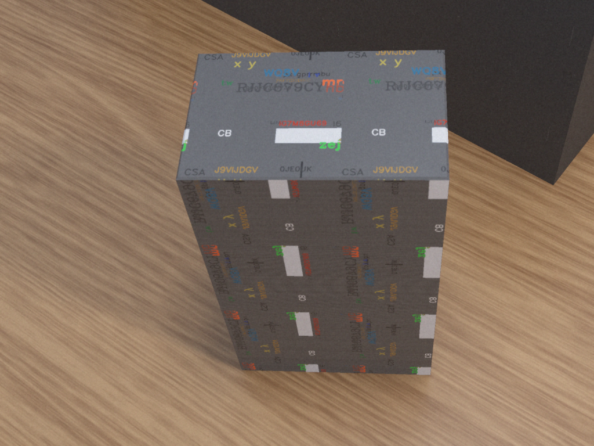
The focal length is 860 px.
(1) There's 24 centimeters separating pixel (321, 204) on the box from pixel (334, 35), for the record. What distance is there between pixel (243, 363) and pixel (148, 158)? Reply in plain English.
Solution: The distance from pixel (243, 363) to pixel (148, 158) is 15.7 centimeters.
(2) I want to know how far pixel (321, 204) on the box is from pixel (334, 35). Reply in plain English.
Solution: The straight-line distance between pixel (321, 204) on the box and pixel (334, 35) is 24 centimeters.
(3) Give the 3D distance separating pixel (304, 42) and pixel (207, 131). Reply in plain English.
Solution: The vector from pixel (304, 42) to pixel (207, 131) has a length of 25.4 centimeters.
